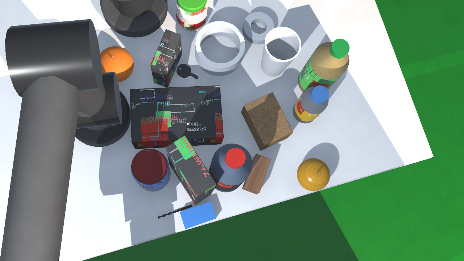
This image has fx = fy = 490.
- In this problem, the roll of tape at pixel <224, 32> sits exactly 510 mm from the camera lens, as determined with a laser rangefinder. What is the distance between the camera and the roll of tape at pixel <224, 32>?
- 510 mm
